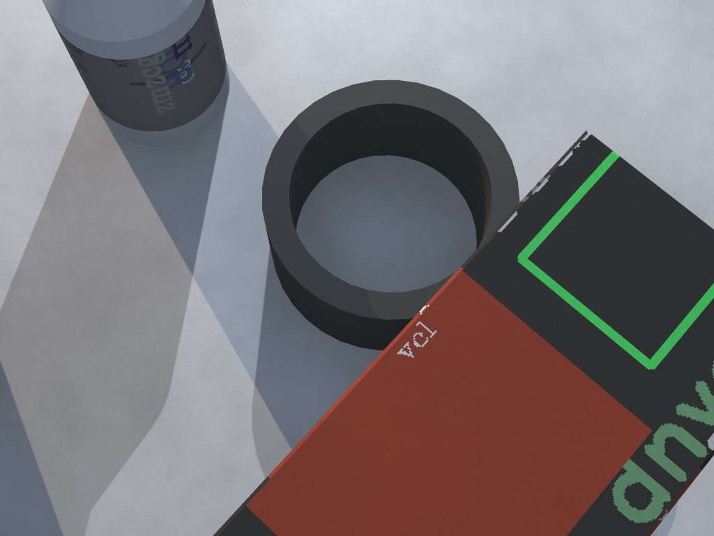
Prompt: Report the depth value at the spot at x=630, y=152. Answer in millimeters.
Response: roughly 432 millimetres

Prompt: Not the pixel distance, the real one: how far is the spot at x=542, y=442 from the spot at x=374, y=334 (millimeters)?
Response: roughly 194 millimetres

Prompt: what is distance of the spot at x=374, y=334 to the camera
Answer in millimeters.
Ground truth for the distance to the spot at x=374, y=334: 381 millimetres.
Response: 381 millimetres

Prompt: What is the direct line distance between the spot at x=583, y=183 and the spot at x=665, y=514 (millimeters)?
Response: roughly 67 millimetres

